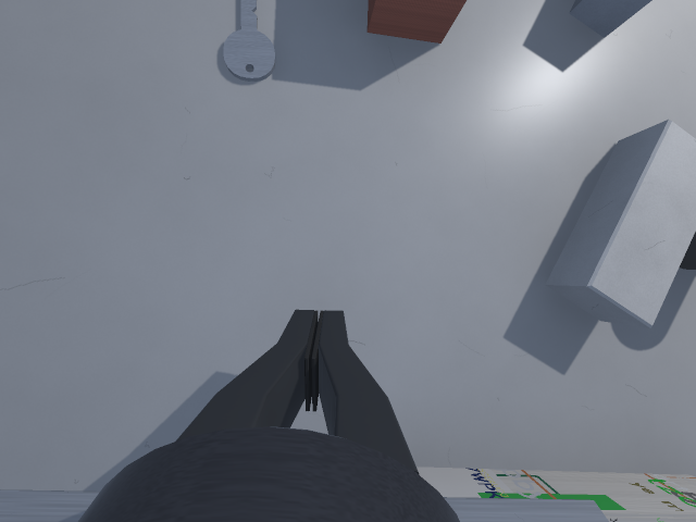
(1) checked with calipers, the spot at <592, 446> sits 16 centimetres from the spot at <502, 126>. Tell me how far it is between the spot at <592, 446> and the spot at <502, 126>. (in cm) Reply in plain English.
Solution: The Euclidean distance from the spot at <592, 446> to the spot at <502, 126> measures 16 centimetres.
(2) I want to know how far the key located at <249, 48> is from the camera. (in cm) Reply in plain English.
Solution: The key located at <249, 48> has a depth from the camera of 13.7 centimetres.
